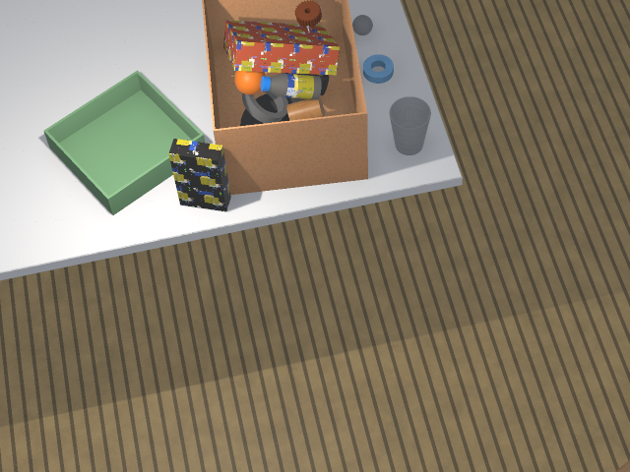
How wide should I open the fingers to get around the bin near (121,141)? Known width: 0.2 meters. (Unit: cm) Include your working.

Actual span ≈ 20.0 cm (your figure)
There's nothing to calculate: the width is 20.0 cm.
